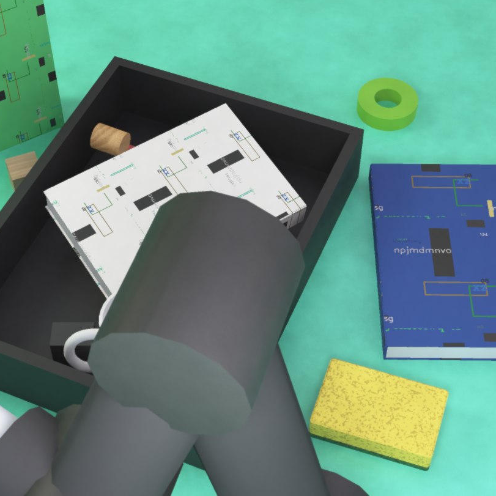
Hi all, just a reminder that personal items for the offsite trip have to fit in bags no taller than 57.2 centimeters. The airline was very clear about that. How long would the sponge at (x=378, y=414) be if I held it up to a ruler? 11.4 centimeters.
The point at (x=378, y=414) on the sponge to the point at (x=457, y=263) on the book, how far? 20.3 centimeters.
